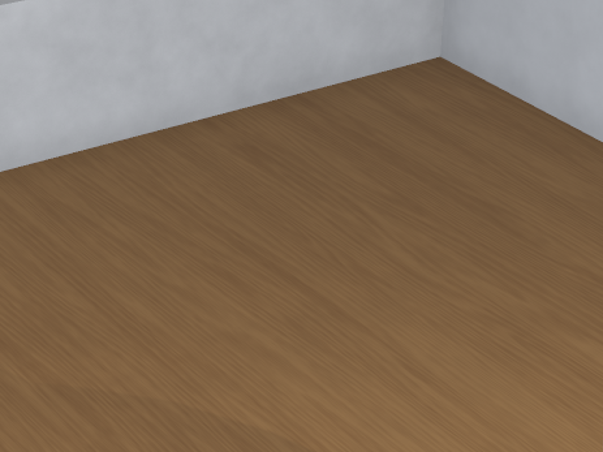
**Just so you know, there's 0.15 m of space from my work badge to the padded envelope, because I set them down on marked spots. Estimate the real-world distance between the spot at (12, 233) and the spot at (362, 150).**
My estimate is 0.4 m.

